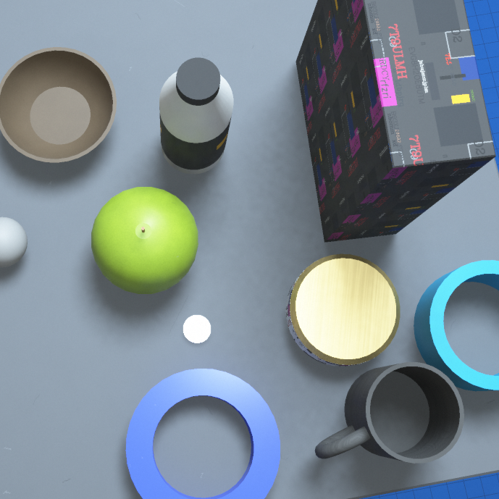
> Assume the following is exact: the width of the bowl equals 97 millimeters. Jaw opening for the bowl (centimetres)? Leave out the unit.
9.7
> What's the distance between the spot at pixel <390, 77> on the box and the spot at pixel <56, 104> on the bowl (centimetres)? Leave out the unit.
33.4
